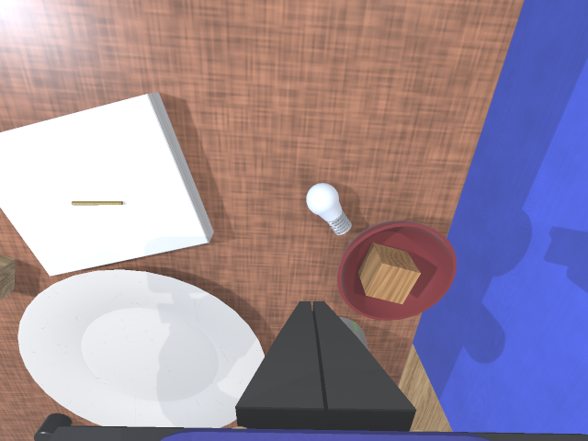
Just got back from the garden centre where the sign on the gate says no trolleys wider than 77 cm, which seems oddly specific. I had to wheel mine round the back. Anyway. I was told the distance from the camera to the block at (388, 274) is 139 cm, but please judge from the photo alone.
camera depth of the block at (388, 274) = 25 cm
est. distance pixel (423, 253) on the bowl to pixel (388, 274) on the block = 5 cm
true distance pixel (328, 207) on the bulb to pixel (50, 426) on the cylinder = 45 cm
